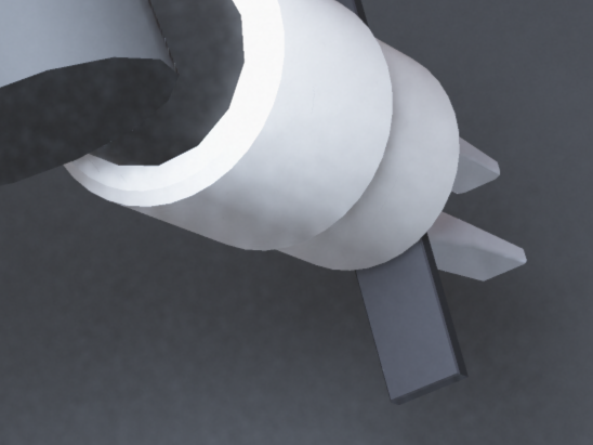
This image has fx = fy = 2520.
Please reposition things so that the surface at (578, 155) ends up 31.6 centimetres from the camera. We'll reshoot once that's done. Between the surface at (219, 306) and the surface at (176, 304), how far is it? 1.5 centimetres
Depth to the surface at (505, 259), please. 72.7 centimetres
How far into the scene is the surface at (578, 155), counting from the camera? 89.3 centimetres
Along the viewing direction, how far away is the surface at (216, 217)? 59.7 centimetres
